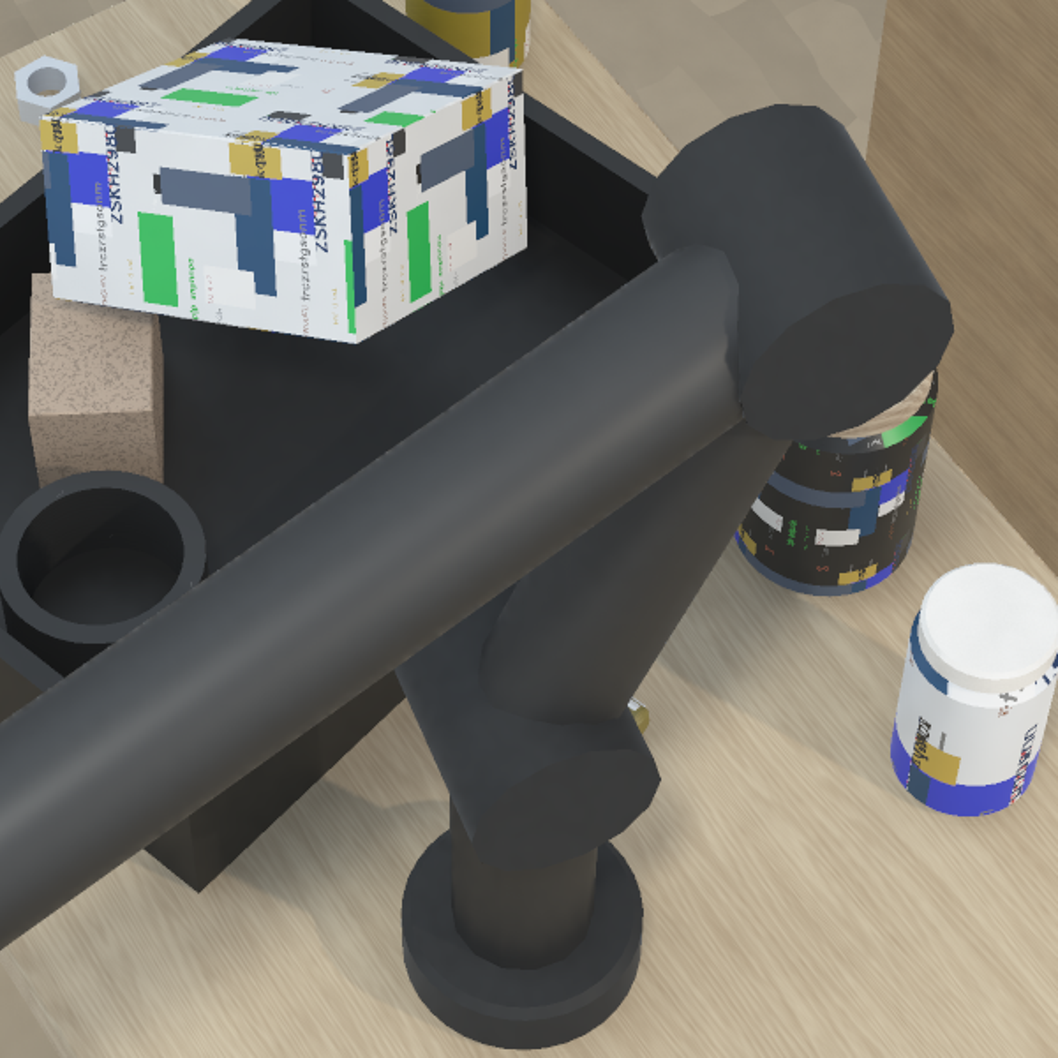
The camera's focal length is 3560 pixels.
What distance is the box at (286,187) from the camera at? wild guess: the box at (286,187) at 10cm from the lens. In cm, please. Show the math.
Real span ~ 22.8 cm
Endpoints: (43, 165), (525, 215)
Span in the image = sqrt((525 - 43)**2 + (215 - 165)**2) = 485 px
Distance from the camera = focal length * real span / span in the image = 3560 * 22.8 / 485 = 167.4 cm
